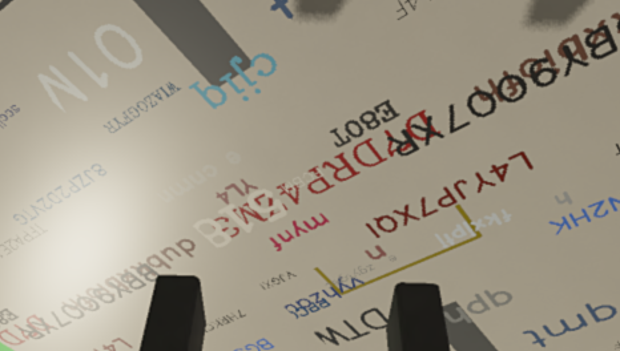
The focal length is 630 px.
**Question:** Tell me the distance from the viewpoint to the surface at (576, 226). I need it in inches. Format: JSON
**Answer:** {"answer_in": 5.4}

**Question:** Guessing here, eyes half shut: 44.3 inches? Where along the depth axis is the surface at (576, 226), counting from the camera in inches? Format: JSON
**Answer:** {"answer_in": 5.4}

